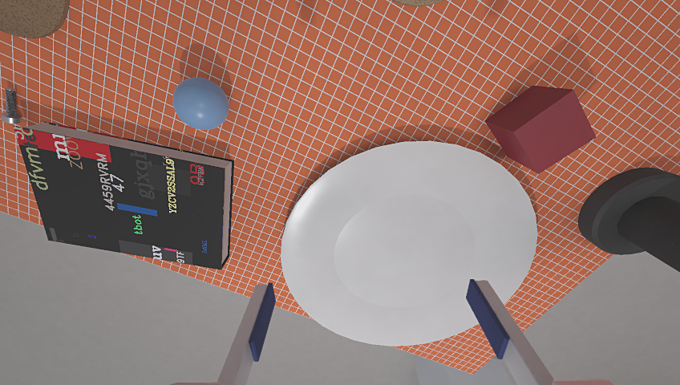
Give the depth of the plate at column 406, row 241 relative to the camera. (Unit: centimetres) 28.6
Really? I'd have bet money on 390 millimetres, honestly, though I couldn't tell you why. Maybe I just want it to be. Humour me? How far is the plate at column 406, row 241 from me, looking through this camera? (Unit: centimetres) 28.6
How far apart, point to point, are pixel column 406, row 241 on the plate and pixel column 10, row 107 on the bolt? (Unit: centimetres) 37.9
